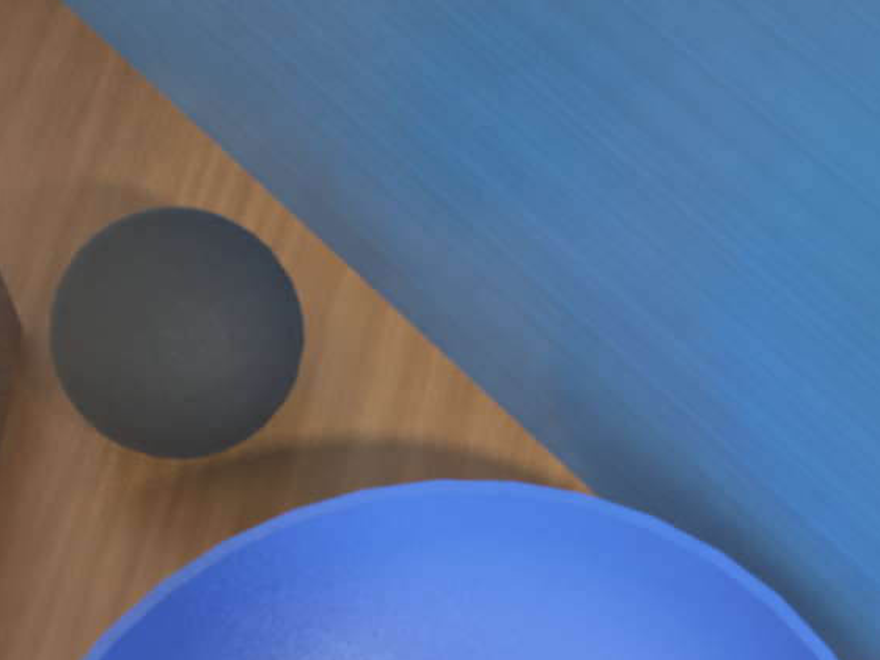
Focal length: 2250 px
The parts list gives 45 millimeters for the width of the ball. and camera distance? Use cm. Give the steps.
Physical size = 4.5 cm (from the question)
Edges: (61, 276), (289, 389)
Size in pixels = √((289 - 61)² + (389 - 276)²) = 254 px
Distance = focal length × physical size / size in pixels = 2250 × 4.5 / 254 = 39.9 cm
